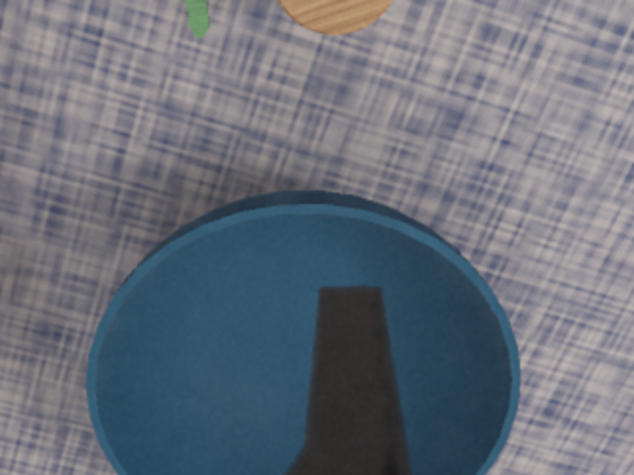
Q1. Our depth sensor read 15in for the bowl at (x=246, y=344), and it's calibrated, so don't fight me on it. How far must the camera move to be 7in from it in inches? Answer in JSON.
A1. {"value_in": 8}

